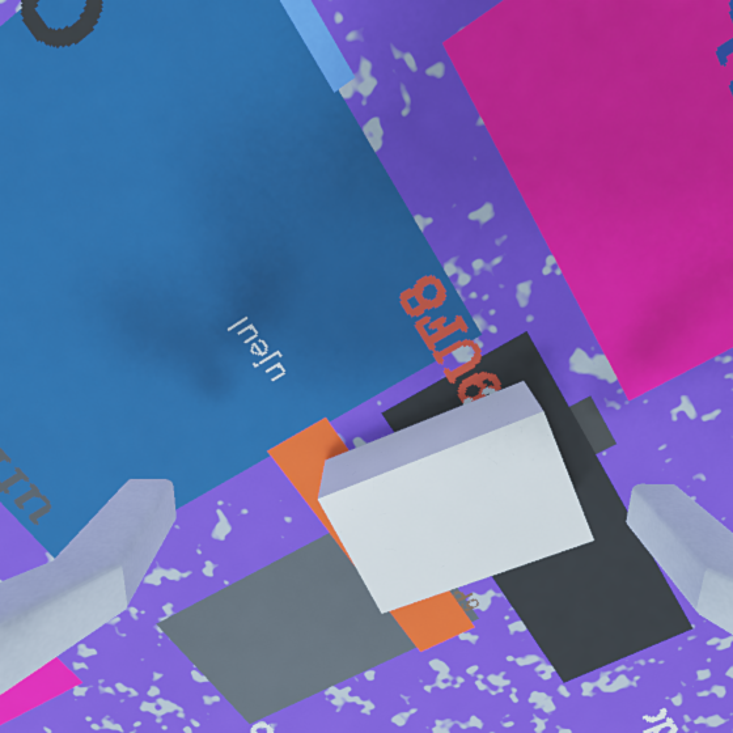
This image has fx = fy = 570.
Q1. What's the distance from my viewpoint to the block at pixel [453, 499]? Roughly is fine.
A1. 14 centimeters

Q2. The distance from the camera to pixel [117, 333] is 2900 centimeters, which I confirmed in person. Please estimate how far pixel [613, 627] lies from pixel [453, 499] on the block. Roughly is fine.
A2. 8 centimeters

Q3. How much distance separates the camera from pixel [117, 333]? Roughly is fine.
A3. I think there's been a mix-up: it looks like 15 centimeters, not 2900 centimeters.

